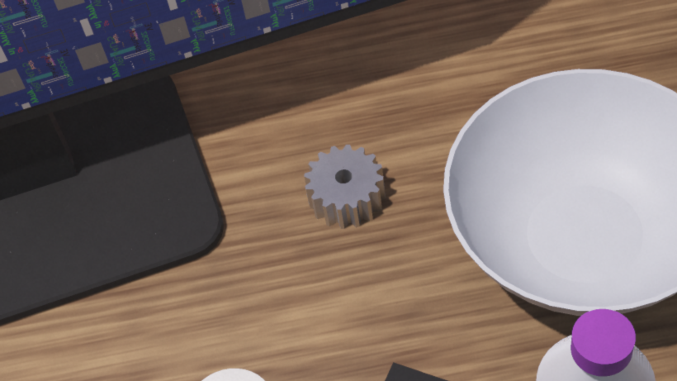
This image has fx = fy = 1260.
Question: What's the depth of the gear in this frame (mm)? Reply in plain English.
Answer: Around 826 mm.

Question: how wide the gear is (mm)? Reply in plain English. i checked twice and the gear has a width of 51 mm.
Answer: That's given as 51 mm.

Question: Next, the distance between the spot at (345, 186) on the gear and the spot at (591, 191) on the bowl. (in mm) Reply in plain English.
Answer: 163 mm

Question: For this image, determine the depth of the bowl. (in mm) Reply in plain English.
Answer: The camera is 837 mm from the bowl.

